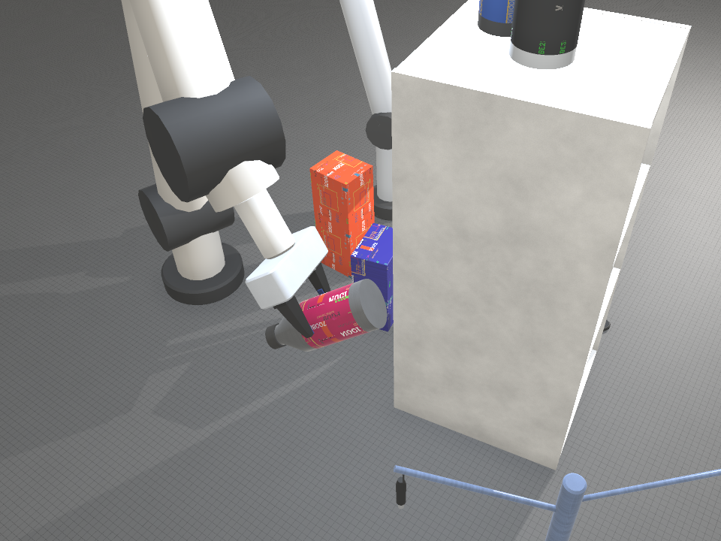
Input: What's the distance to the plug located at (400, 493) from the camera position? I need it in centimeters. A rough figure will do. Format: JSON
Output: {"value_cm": 63}
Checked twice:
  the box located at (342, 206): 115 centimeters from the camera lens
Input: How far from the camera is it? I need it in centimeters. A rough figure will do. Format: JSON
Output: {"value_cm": 115}
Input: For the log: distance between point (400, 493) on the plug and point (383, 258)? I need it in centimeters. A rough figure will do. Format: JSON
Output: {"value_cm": 48}
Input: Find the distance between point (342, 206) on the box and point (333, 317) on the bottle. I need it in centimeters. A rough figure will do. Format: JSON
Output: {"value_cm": 39}
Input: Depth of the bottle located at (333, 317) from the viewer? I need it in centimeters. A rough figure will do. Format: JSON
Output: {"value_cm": 80}
